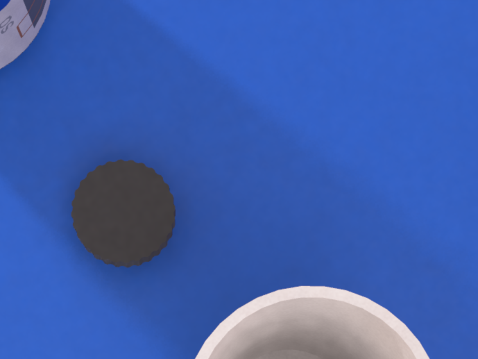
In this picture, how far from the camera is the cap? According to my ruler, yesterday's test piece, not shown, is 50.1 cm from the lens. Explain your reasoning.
Physical size ~ 3.3 cm
Edge pixels: (71, 213), (175, 213)
Size in the image = 175 - 71 = 104 px
Focal length ~ 1450 px
Distance = focal length * physical size / size in the image = 1450 * 3.3 / 104 = 46.0 cm
